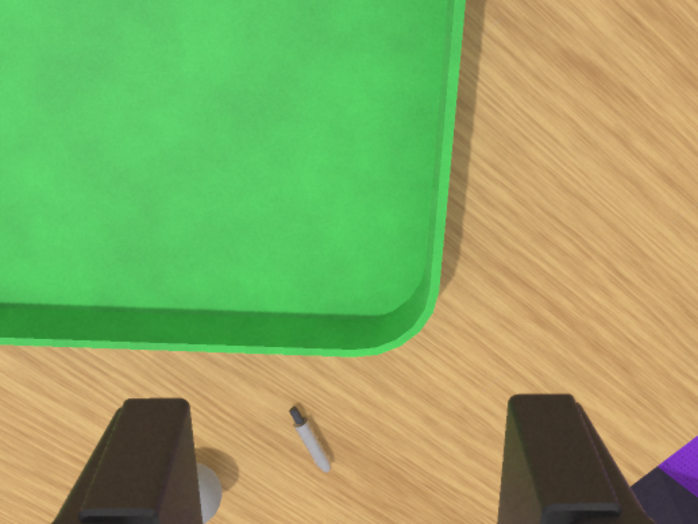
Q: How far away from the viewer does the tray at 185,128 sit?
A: 425 millimeters.
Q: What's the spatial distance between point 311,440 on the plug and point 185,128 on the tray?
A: 209 millimeters.
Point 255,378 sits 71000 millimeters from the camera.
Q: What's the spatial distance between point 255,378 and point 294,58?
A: 199 millimeters.
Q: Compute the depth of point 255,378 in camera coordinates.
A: That 71000 millimeters doesn't fit this picture. I'd estimate 502 millimeters.
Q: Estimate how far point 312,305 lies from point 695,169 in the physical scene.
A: 221 millimeters.
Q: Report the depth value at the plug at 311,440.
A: 512 millimeters.
